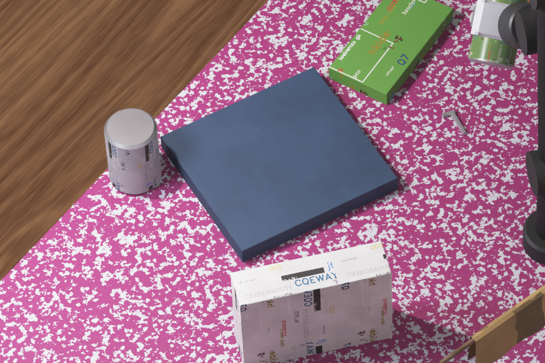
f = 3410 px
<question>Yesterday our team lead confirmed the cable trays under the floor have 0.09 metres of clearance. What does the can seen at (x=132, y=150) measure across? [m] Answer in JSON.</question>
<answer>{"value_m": 0.07}</answer>
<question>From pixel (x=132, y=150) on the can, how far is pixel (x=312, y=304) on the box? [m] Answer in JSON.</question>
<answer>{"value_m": 0.37}</answer>
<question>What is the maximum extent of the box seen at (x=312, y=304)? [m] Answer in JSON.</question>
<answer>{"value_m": 0.22}</answer>
